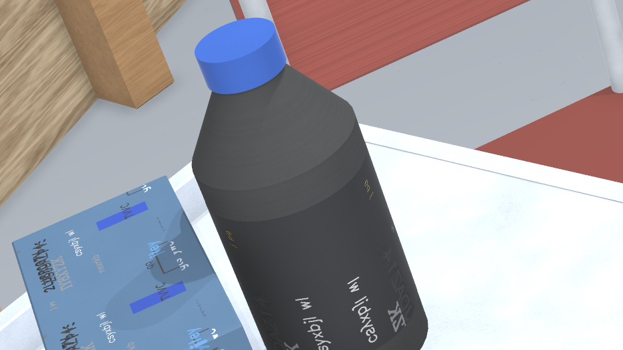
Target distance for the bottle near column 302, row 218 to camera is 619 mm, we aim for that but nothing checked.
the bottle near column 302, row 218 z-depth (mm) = 647
